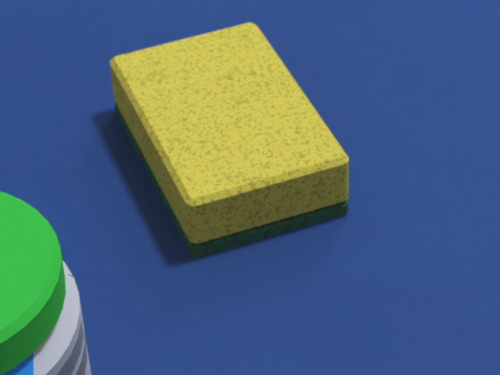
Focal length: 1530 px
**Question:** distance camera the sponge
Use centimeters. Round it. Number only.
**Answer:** 57

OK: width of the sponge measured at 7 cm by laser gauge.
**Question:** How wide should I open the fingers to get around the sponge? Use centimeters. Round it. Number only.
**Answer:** 7

